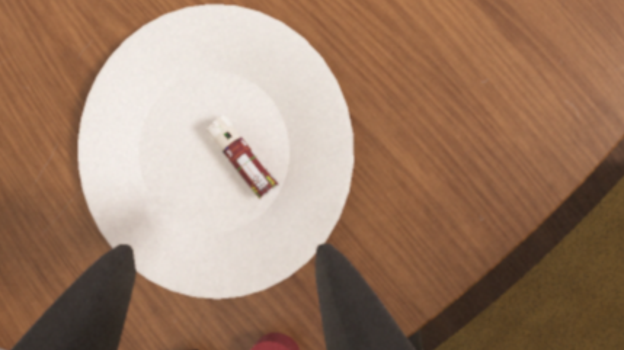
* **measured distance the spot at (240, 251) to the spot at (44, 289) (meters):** 0.164
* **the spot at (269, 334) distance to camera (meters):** 0.28
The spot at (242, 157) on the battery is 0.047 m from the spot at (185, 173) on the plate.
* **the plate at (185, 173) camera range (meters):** 0.303
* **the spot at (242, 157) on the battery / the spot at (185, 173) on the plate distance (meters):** 0.047
